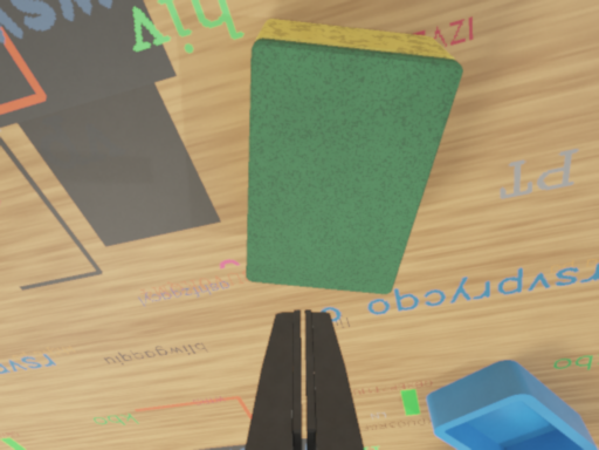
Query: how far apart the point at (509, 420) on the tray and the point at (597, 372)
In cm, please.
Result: 7.1
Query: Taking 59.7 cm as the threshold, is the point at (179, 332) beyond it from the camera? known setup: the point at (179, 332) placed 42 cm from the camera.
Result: no
